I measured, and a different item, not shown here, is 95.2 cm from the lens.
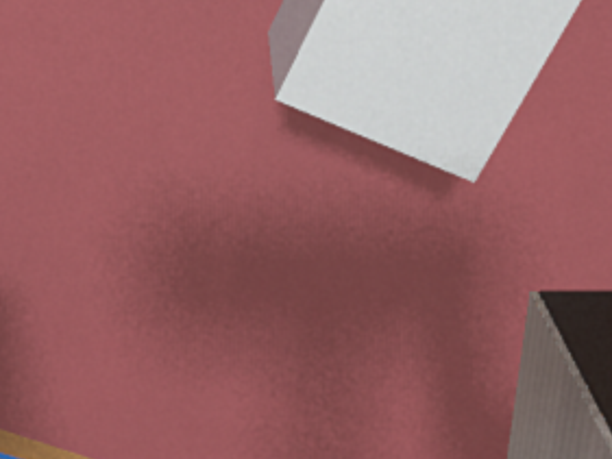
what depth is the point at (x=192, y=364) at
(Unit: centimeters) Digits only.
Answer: 22.1
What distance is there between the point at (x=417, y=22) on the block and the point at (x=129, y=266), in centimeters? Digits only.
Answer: 8.7
